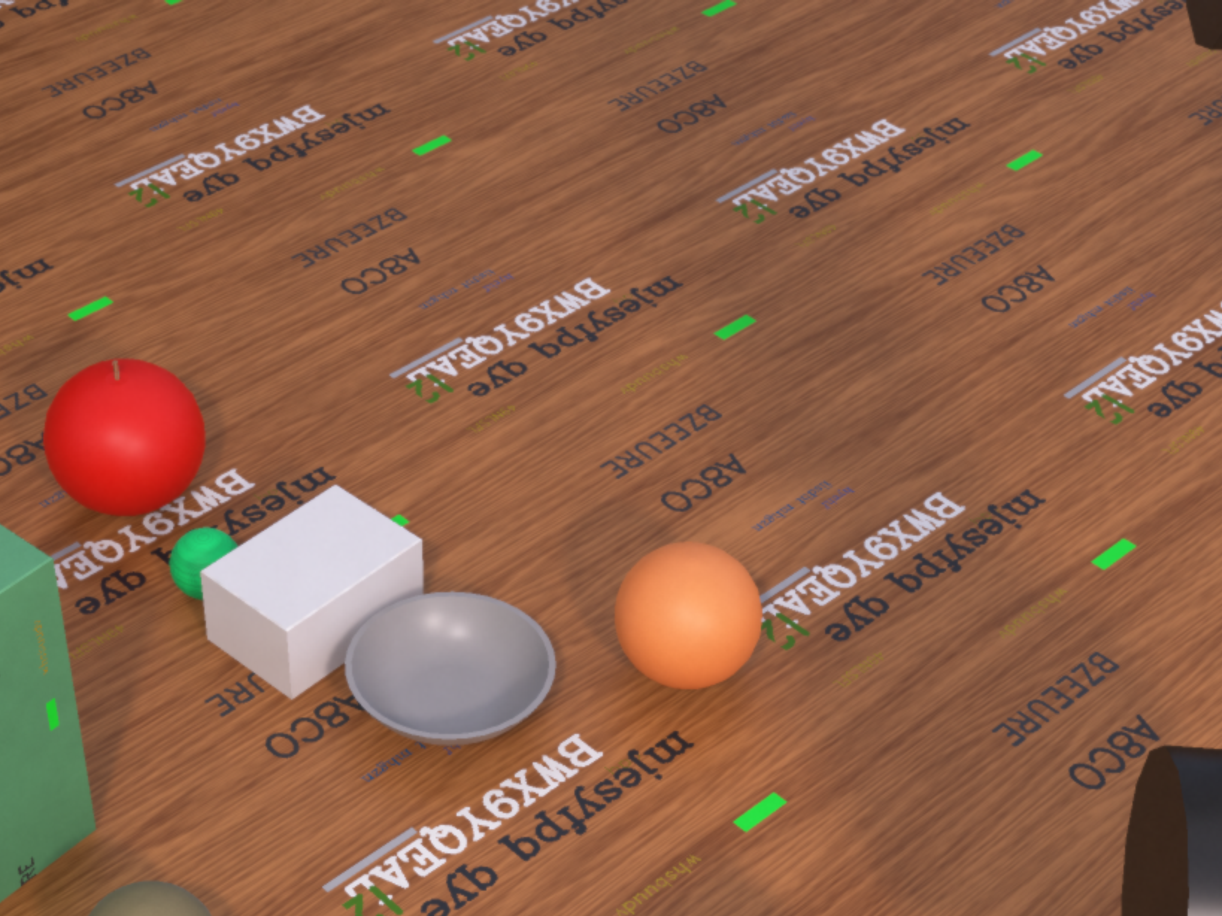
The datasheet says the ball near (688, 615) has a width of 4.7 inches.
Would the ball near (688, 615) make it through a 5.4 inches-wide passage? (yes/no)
yes
